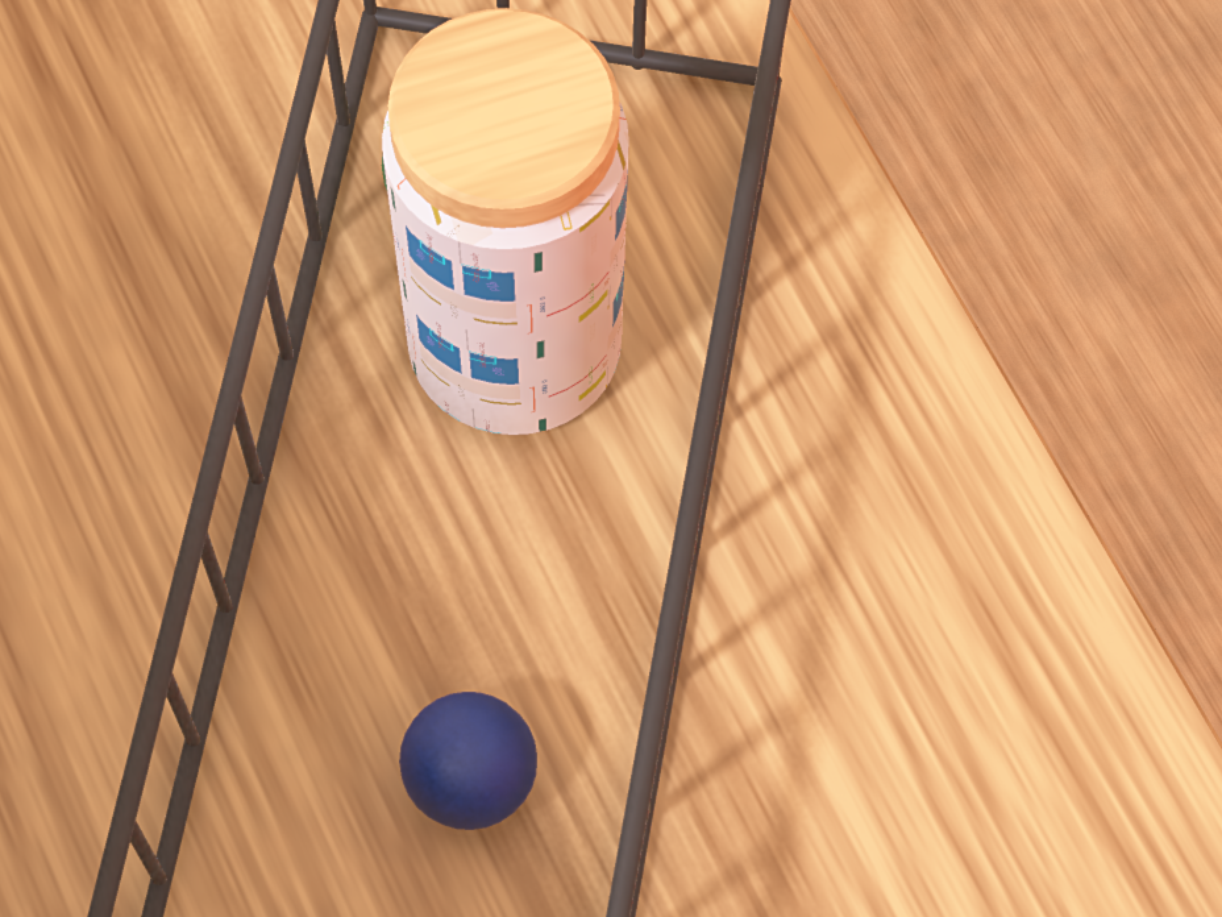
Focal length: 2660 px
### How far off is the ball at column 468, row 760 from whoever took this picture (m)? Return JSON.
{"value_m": 0.802}

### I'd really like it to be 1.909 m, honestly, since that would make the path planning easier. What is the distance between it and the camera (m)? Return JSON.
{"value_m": 0.802}

